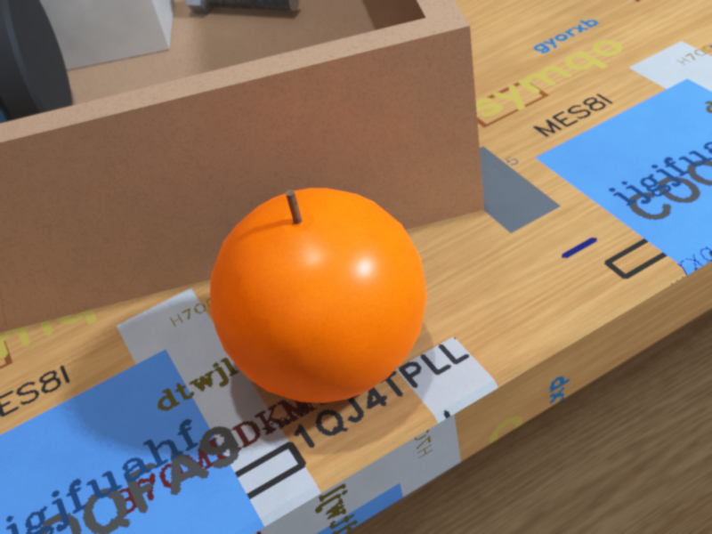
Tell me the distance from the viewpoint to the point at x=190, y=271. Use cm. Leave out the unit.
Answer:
31
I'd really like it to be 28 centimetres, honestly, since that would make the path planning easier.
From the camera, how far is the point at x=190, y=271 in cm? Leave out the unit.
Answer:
31
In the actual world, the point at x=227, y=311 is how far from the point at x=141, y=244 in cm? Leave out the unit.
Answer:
7.3
